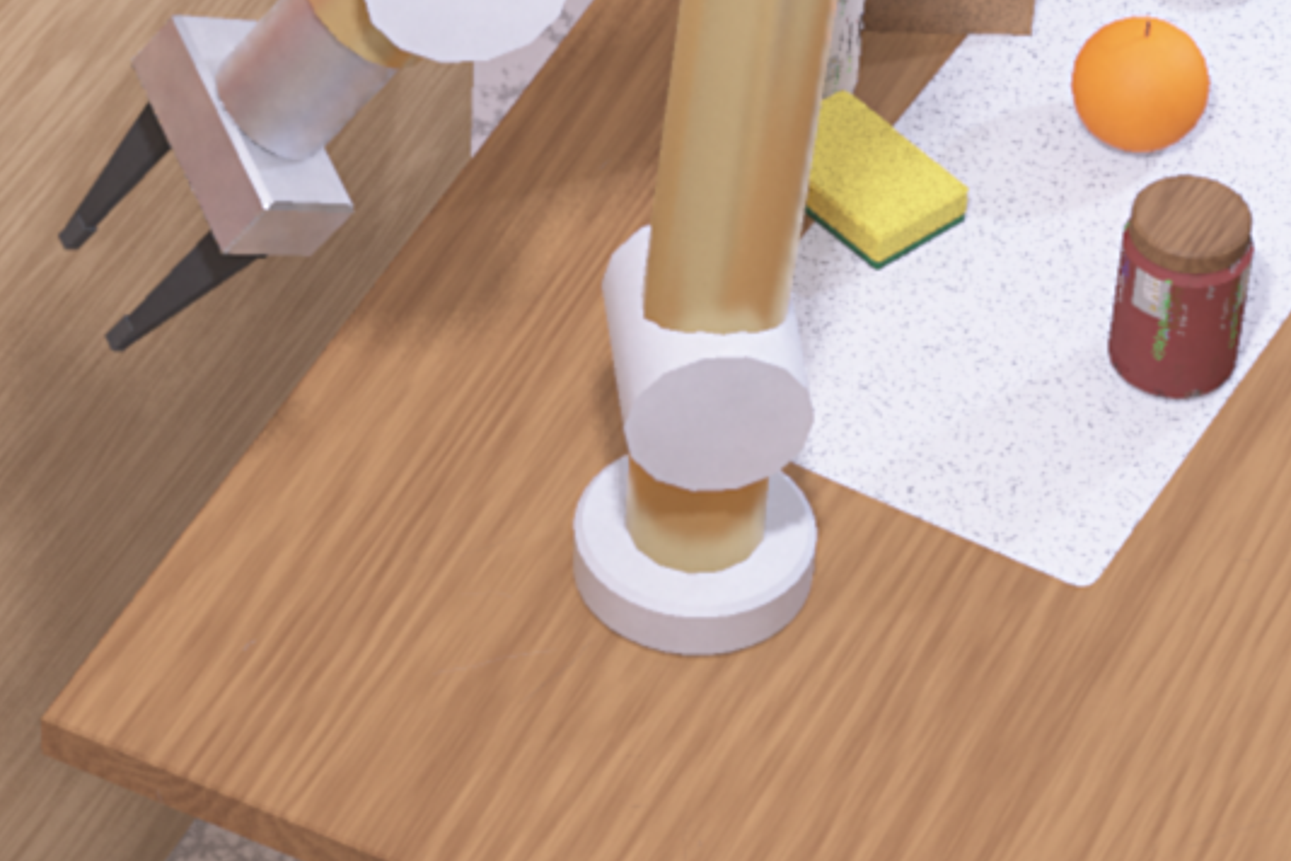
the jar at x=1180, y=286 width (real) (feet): 0.2
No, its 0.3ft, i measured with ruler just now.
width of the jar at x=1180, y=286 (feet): 0.3
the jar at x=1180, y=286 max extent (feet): 0.5
